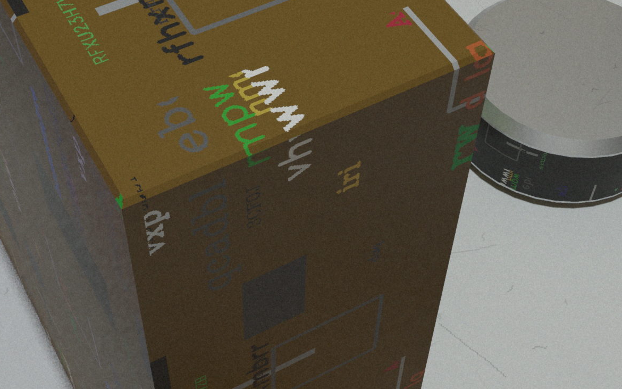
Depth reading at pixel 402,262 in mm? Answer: 197
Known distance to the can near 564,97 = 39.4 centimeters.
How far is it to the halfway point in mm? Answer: 197
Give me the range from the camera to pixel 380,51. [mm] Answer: 162
